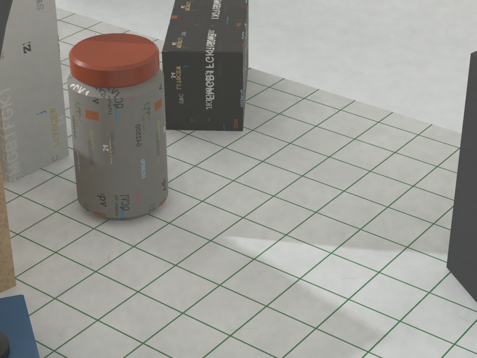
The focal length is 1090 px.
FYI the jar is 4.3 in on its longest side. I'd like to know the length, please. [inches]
4.3 in.

